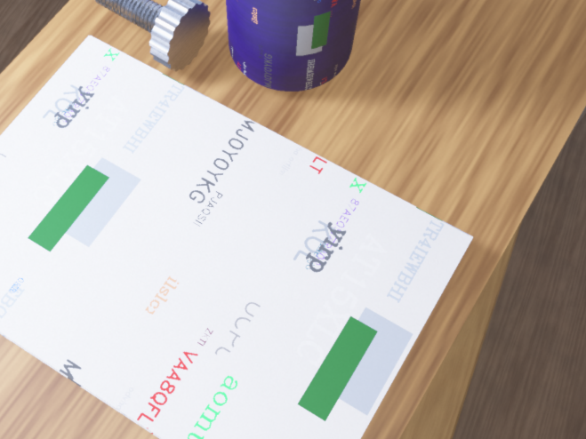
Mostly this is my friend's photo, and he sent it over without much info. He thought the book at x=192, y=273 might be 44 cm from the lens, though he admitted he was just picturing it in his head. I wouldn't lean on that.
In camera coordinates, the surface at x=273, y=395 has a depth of 30 cm.
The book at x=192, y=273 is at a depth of 32 cm.
